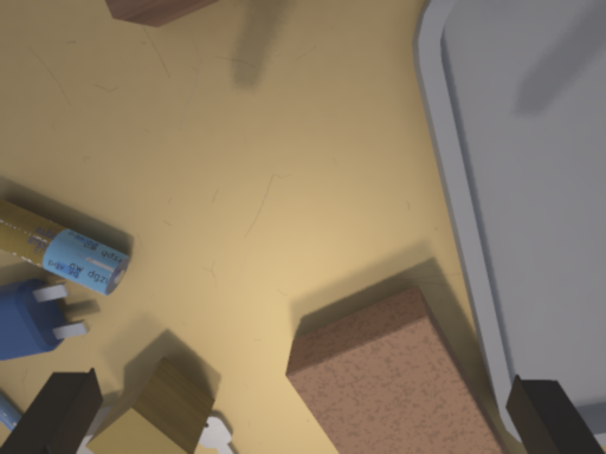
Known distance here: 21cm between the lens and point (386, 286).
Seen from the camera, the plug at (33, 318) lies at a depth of 21.4cm.
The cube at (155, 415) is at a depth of 20.9cm.
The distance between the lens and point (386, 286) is 21cm.
